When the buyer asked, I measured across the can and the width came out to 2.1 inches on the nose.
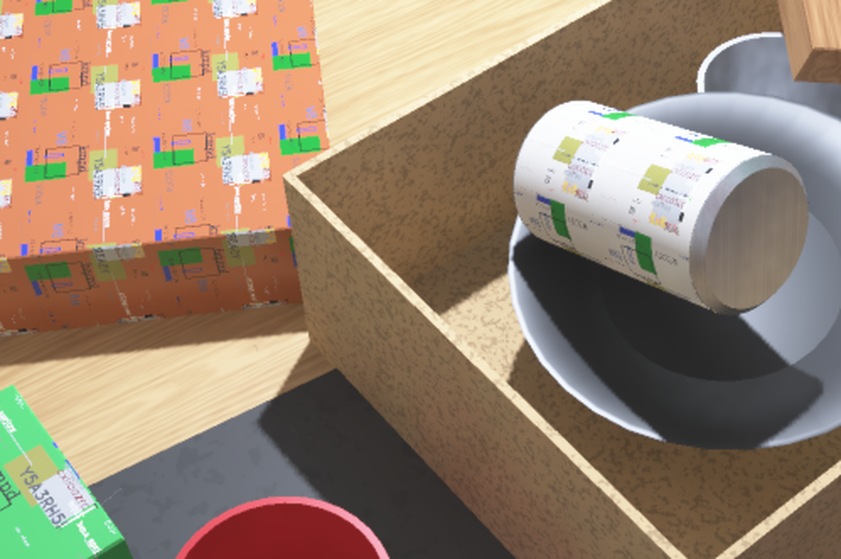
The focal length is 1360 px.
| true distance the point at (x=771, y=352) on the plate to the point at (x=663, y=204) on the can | 3.6 inches. |
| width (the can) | 2.1 inches. |
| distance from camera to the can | 17.8 inches. |
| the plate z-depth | 20.3 inches. |
